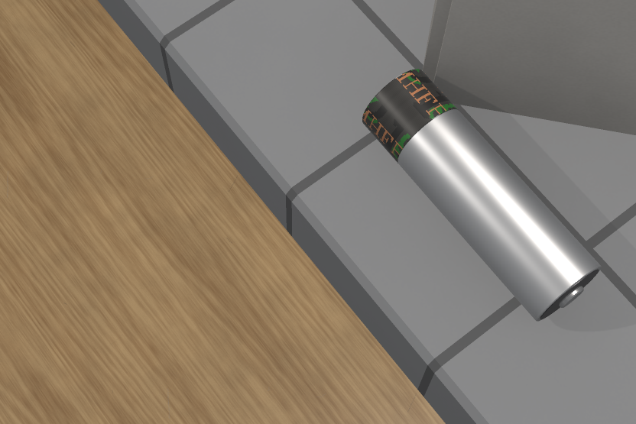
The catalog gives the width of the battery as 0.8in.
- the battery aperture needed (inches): 0.8
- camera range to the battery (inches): 10.9
